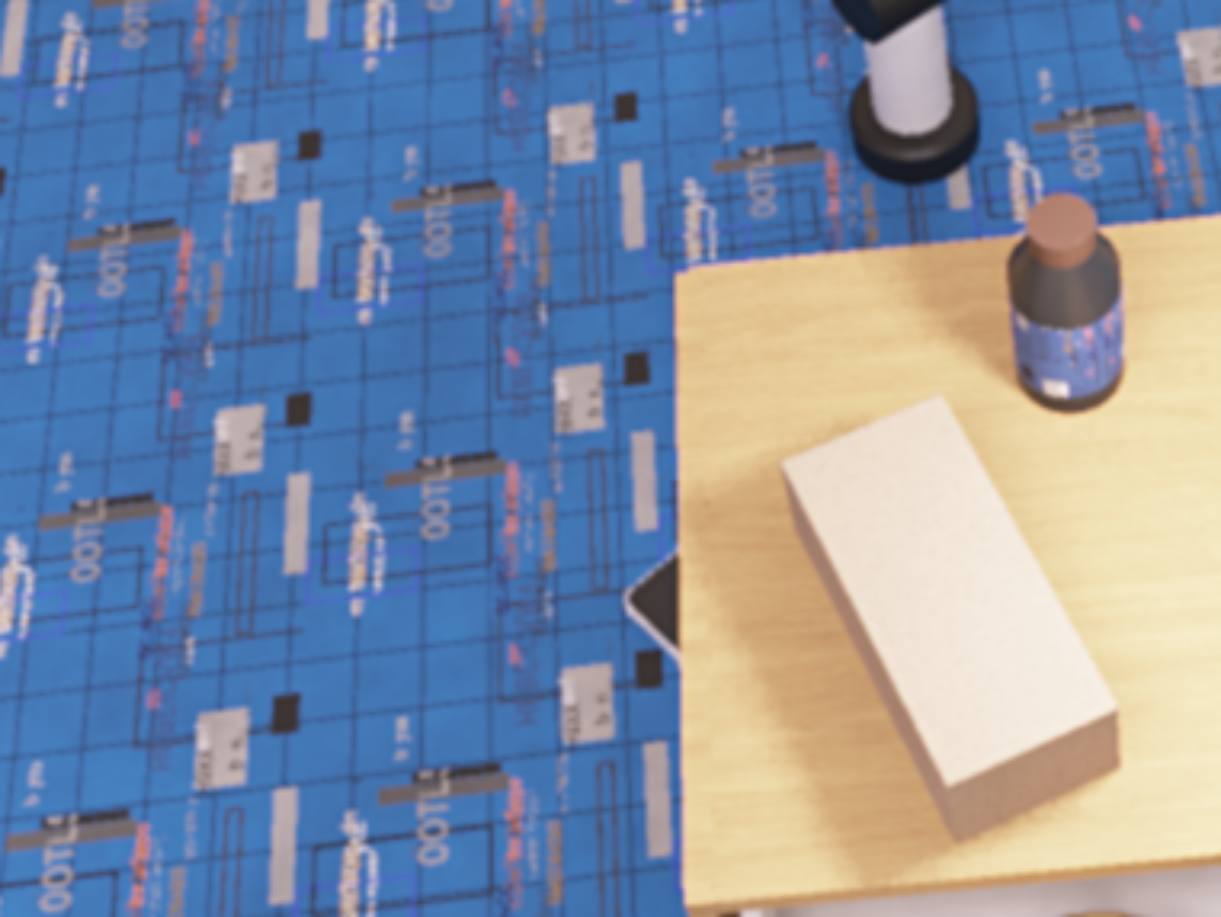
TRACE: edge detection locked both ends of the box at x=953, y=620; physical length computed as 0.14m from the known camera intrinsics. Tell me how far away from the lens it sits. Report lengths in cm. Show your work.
Real size ≈ 14.0 cm (given)
Edge pixels: (860, 429), (1049, 801)
Size in pixels = sqrt((1049 - 860)^2 + (801 - 429)^2) = 417 px
Focal length ≈ 2990 px
Depth = focal length * real size / size in pixels = 2990 * 14.0 / 417 = 100.4 cm
